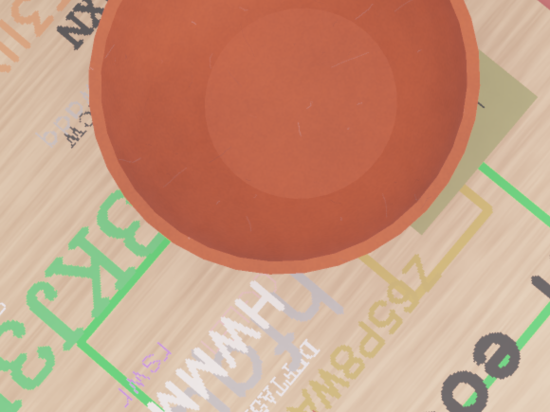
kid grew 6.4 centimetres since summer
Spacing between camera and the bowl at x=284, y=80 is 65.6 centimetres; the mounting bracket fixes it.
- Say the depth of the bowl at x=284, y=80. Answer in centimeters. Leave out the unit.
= 65.6
